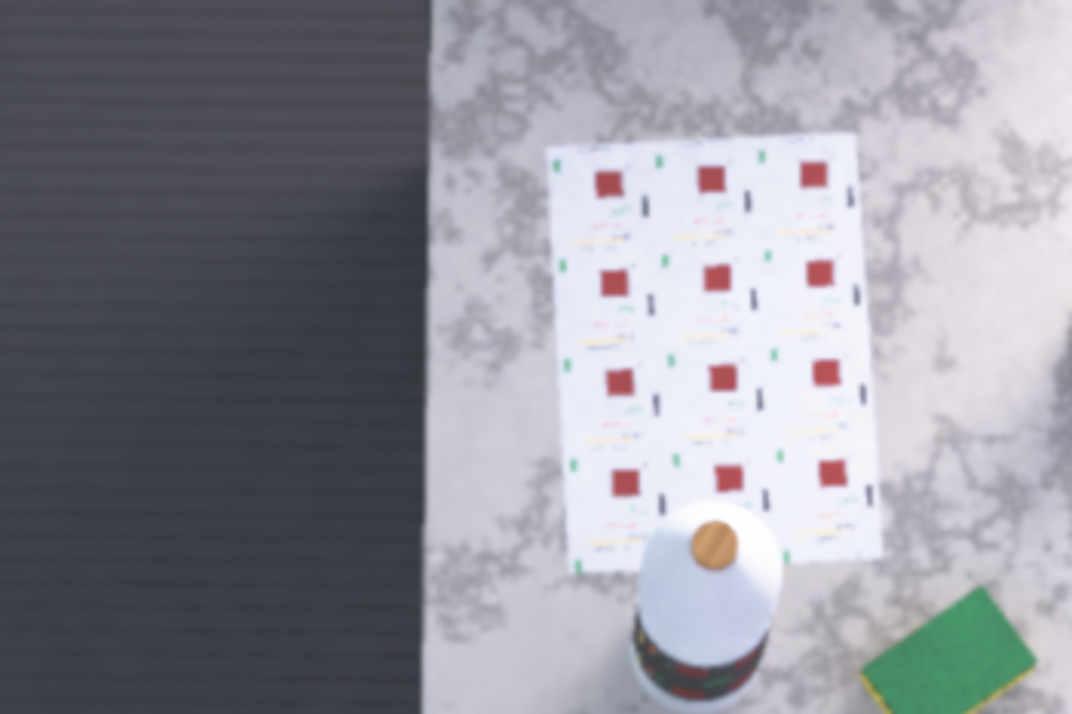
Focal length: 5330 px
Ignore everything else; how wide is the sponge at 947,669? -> 7 centimetres.
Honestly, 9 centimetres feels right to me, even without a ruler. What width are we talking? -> 7 centimetres.
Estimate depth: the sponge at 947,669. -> 353 centimetres.
